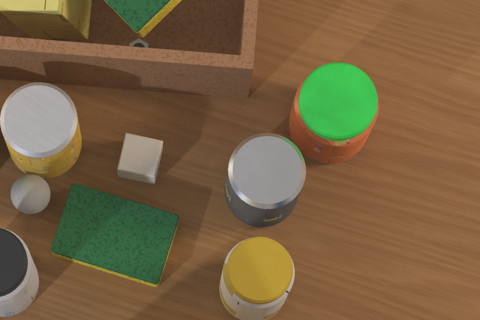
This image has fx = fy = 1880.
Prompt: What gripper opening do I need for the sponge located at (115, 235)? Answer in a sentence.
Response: The physical width of the sponge located at (115, 235) comes out to 0.08 m.

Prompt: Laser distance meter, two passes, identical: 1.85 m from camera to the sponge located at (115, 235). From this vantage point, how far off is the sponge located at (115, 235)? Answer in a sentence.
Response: Measured from the camera, the sponge located at (115, 235) is 1.85 m away.

